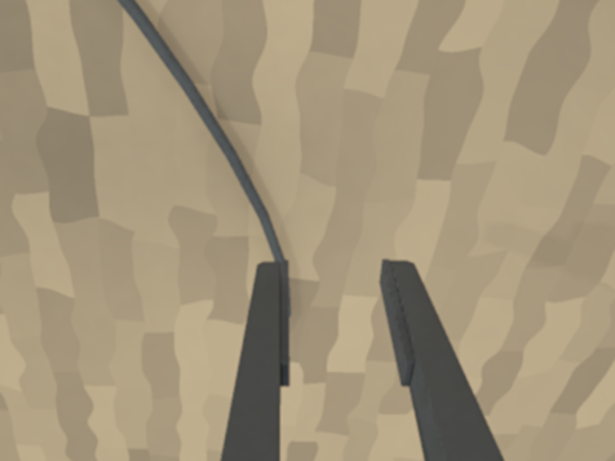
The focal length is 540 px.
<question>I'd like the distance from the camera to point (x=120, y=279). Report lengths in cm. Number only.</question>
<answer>17.4</answer>
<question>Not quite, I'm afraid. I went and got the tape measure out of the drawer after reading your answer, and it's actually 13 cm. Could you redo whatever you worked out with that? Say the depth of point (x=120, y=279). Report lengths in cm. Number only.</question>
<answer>13</answer>
